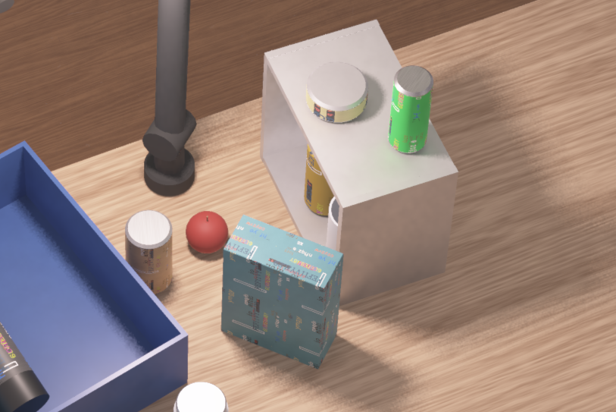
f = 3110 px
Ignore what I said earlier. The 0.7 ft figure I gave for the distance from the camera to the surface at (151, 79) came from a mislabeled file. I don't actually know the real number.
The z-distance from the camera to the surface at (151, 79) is 18.4 ft.
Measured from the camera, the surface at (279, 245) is 13.8 ft away.
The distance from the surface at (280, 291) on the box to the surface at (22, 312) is 1.3 ft.
